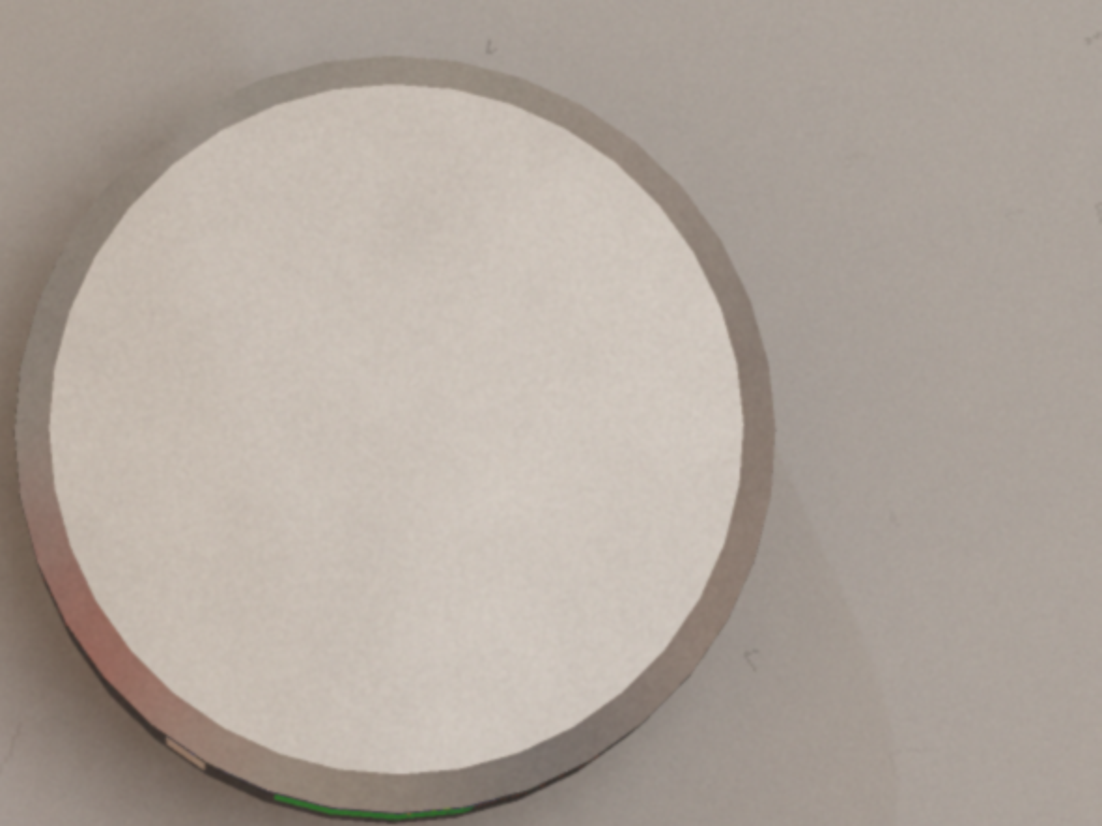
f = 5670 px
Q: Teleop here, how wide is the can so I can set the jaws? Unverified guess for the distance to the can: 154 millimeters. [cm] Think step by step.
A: Depth ≈ 63.2 cm
Endpoints: (122, 707), (661, 168)
Span in pixels = √((661 − 122)² + (707 − 168)²) = 762 px
Real span = depth × span in pixels / focal length = 63.2 × 762 / 5670 = 8.5 cm
